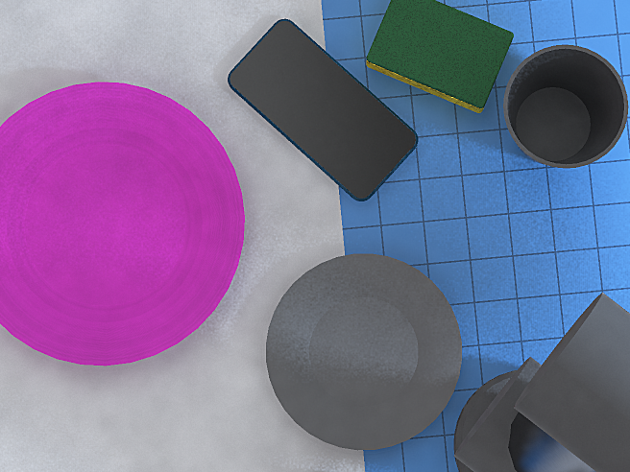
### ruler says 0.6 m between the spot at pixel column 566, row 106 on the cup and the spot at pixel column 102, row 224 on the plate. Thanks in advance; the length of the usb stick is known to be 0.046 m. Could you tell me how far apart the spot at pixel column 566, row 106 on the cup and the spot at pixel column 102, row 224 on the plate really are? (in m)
0.6 m

